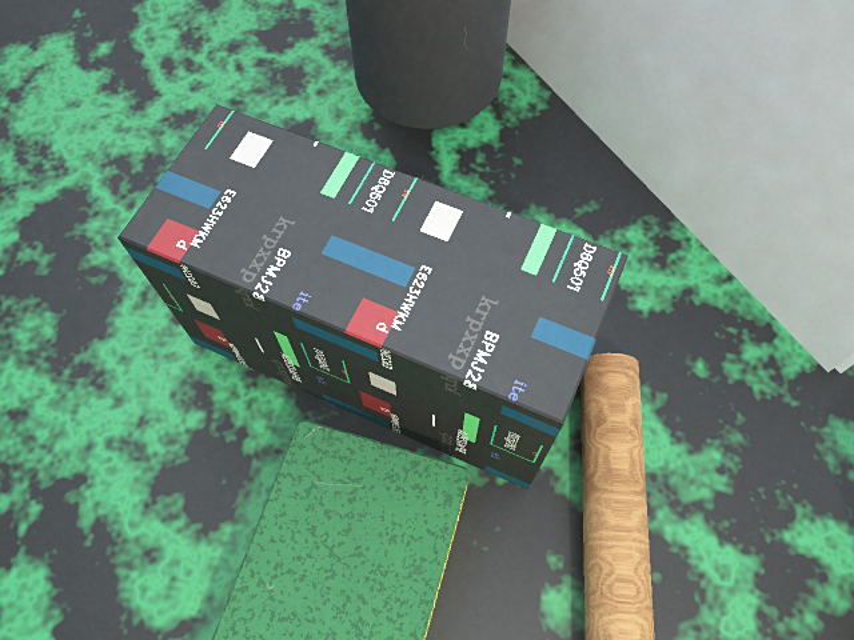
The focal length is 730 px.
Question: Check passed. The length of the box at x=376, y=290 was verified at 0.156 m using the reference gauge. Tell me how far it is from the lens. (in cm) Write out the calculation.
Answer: Real size = 15.6 cm (given)
Opposite edges: (142, 205), (583, 374)
Size in the image = √((583 - 142)² + (374 - 205)²) = 472 px
Depth = focal length · real size / size in the image = 730 · 15.6 / 472 = 24.1 cm
